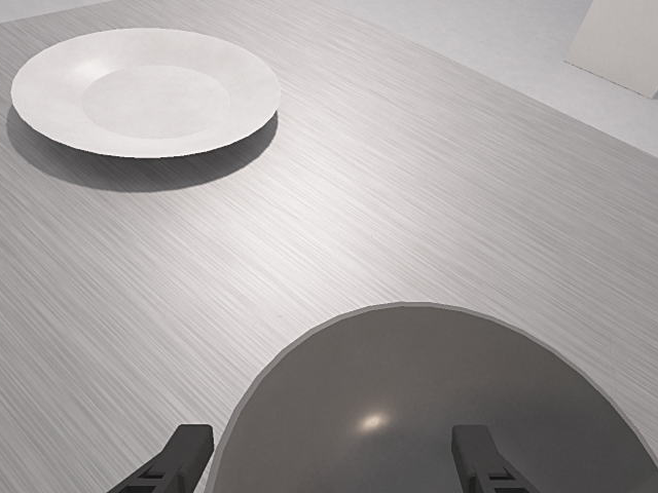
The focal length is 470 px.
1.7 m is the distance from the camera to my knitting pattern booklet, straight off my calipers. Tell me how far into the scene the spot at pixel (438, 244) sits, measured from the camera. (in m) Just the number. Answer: 0.401
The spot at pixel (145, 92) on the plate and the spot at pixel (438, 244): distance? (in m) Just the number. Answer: 0.335
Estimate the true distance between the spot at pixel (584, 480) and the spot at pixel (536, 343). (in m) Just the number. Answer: 0.071
